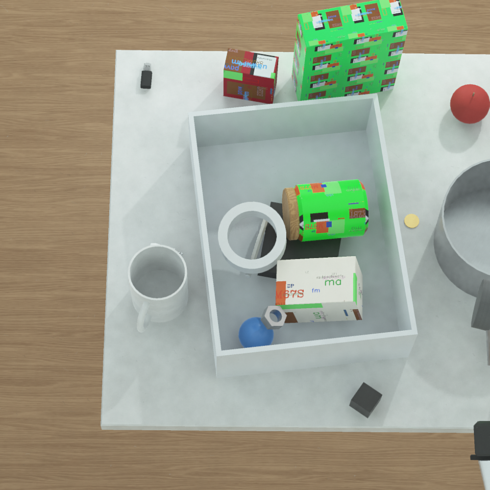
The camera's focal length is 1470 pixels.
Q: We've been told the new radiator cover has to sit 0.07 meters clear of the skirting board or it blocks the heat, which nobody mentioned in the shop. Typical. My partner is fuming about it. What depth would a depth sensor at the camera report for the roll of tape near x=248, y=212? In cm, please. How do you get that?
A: Real size ~ 10.3 cm
Opposite edges: (218, 237), (285, 237)
Size in the image = 285 - 218 = 67 px
Distance = focal length * real size / size in the image = 1470 * 10.3 / 67 = 226.0 cm
